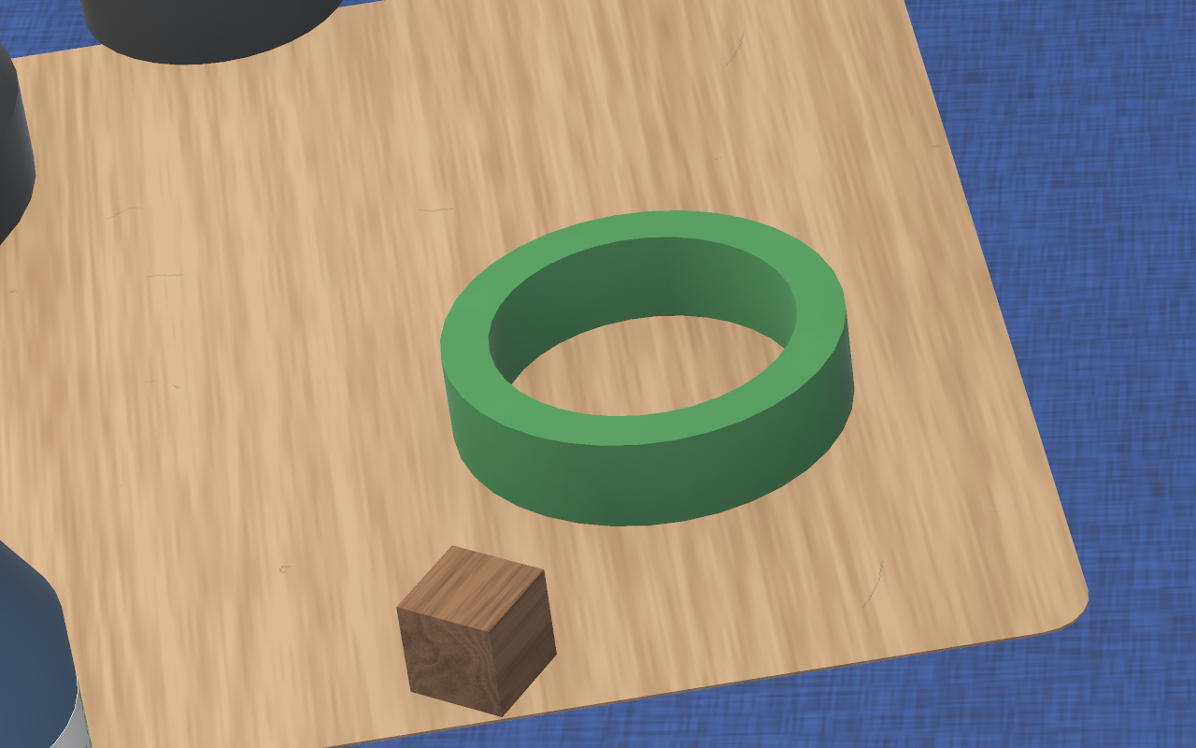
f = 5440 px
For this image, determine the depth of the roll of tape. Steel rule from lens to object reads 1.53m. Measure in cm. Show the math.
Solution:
Depth ≈ 153.0 cm (from the question)
Answer: 153.0 cm
